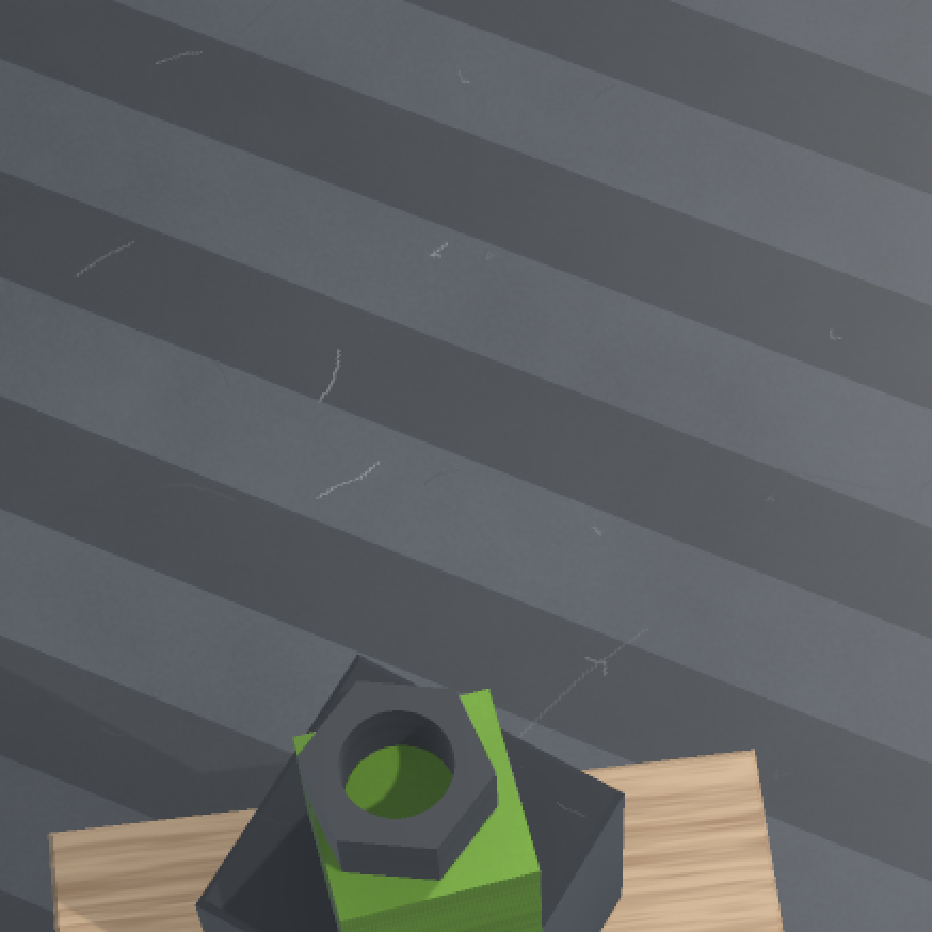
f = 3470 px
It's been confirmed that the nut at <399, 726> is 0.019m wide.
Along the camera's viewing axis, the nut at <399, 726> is 0.374m out.
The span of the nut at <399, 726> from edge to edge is 0.019m.
